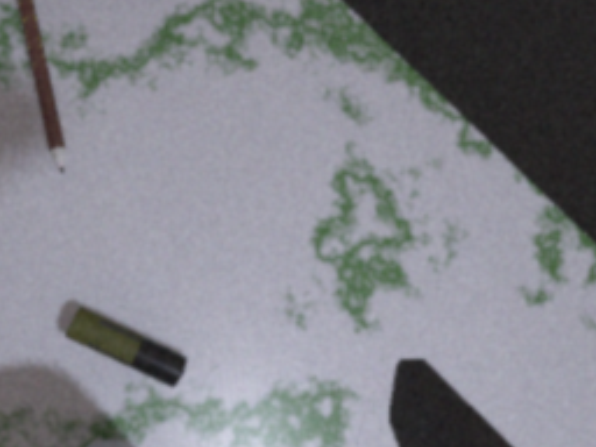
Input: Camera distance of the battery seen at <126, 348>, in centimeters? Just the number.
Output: 35.4
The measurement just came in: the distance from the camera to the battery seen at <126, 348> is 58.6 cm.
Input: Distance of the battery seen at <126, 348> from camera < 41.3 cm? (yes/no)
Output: no
